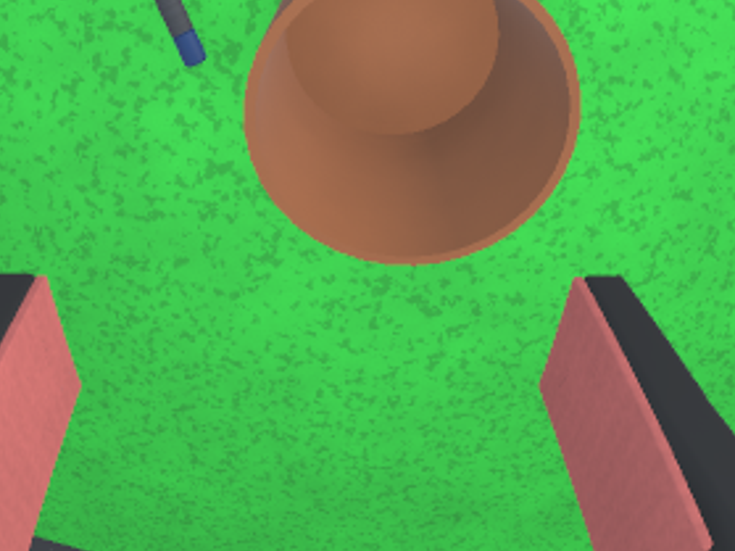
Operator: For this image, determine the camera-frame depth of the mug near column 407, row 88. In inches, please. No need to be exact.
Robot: 9 in
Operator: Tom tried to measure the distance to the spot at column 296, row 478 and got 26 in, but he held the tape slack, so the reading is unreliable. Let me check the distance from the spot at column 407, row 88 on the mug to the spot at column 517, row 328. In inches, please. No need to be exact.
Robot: 6 in
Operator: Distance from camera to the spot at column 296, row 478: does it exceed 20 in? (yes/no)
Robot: no
